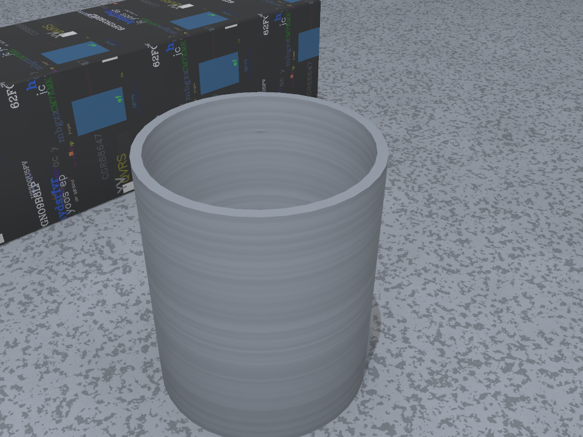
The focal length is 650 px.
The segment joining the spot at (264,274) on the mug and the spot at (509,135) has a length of 9.7 in.
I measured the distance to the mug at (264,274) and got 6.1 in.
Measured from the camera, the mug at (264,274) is 6.1 in away.
